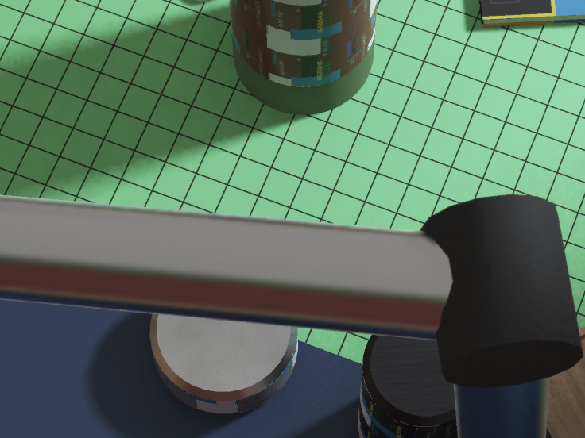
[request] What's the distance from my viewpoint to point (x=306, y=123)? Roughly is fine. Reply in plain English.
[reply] Somewhere near 133 cm.
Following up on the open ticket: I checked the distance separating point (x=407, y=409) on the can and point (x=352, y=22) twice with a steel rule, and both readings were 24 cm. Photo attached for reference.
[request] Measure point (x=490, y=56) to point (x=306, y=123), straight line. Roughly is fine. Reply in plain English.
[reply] 12 cm
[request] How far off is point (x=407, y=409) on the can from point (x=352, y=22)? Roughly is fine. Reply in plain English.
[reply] I get 24 cm.
